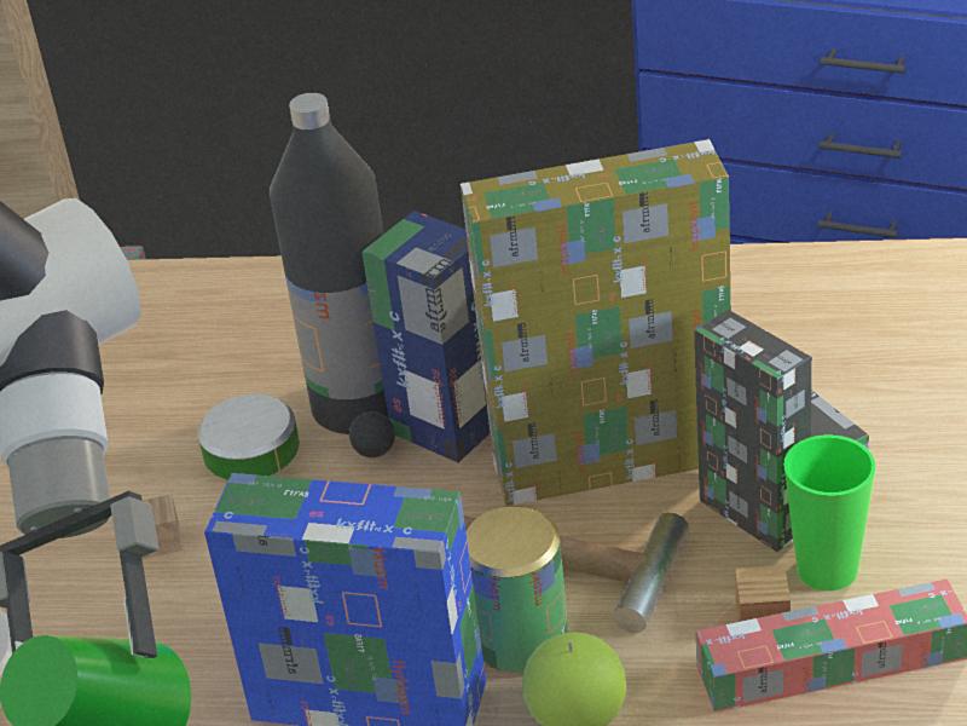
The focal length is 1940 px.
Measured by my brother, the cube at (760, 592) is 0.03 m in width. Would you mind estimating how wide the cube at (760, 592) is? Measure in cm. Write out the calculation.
True span ~ 3.0 cm (from the question)
No estimate is needed, so the answer is 3.0 cm.
